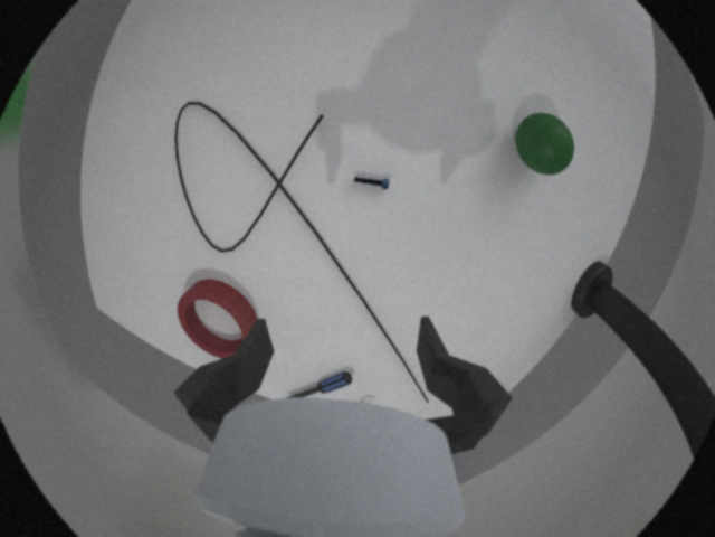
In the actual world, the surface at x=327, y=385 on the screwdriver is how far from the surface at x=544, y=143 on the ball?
340 millimeters.
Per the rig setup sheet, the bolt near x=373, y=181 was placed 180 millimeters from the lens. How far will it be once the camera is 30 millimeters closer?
150 millimeters.
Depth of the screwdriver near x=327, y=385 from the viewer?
272 millimeters.
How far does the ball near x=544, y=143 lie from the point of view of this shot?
124 millimeters.
